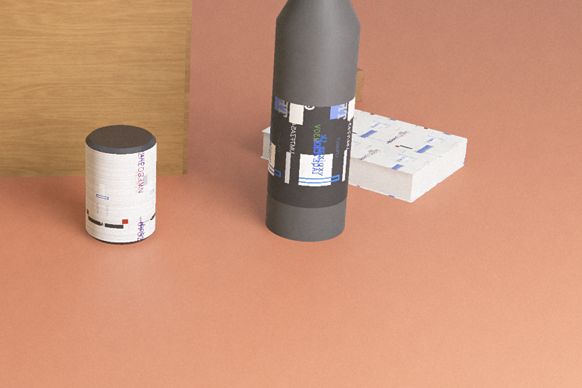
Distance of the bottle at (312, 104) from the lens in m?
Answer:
It's about 1.33 m away.
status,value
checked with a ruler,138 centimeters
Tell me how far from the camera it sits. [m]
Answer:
Using the given value, 1.38 m.
